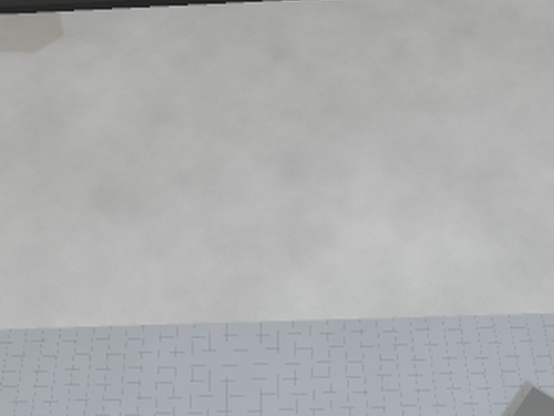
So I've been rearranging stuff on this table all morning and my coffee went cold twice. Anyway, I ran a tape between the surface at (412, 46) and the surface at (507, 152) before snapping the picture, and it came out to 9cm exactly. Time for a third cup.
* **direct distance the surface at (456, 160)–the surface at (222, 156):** 12cm
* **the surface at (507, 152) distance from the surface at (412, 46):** 9cm
